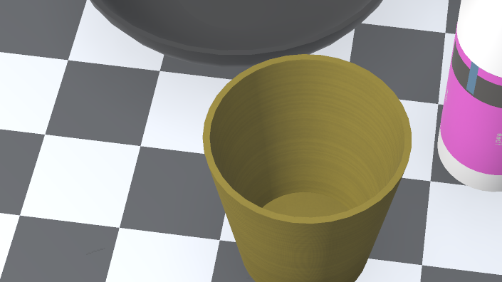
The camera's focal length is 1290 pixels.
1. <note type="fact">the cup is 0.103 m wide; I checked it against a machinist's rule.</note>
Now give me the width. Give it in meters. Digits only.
0.103
